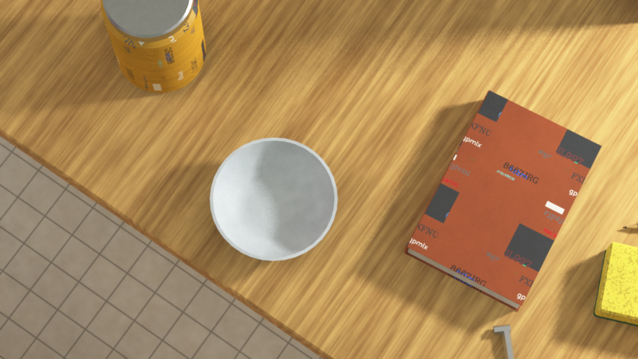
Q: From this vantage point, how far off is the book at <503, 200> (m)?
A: 1.45
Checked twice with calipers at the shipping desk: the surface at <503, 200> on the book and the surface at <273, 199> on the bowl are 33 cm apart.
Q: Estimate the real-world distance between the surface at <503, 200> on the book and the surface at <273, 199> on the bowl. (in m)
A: 0.33
